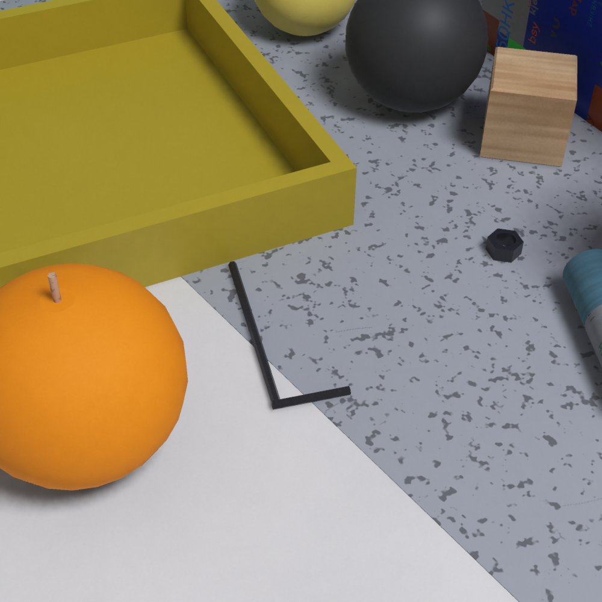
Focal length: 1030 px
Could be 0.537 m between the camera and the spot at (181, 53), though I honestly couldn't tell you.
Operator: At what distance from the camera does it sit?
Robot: roughly 0.533 m
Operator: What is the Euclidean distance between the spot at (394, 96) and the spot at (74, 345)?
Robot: roughly 0.23 m
